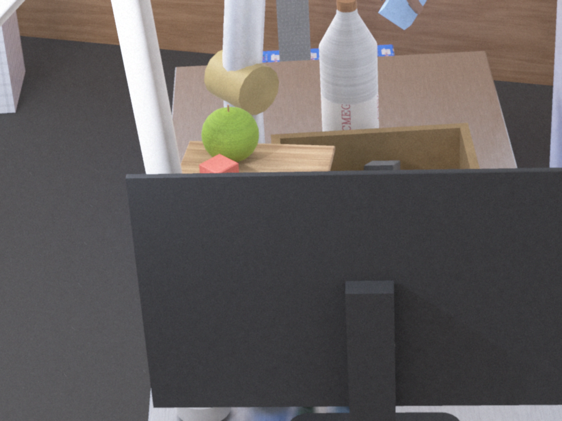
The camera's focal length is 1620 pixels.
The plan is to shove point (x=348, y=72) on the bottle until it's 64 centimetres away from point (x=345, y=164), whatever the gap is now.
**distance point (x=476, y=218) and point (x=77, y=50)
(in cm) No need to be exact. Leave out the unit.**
334

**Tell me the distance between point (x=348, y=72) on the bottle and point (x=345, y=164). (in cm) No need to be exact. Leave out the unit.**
15

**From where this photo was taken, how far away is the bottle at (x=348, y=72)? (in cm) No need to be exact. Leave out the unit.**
242

